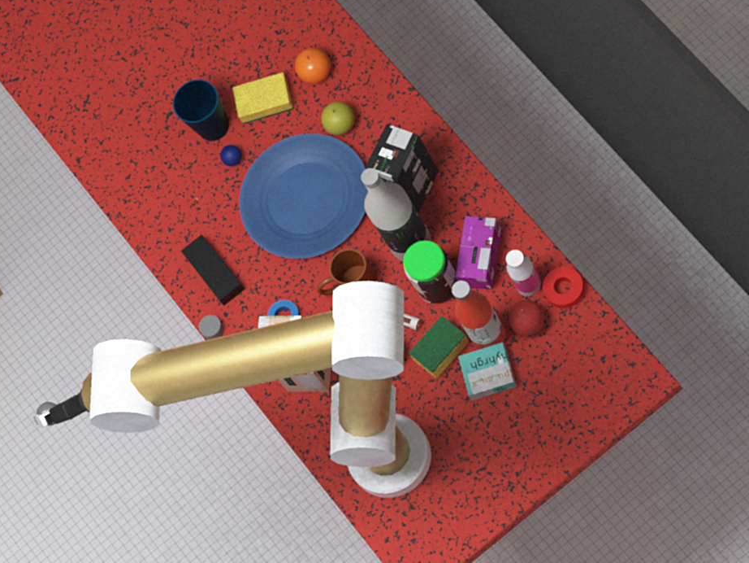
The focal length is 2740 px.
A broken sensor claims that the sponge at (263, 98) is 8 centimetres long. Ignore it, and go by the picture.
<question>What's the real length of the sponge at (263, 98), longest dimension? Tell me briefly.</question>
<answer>Around 10 centimetres long.</answer>
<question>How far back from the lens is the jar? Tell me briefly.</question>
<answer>Approximately 472 centimetres.</answer>
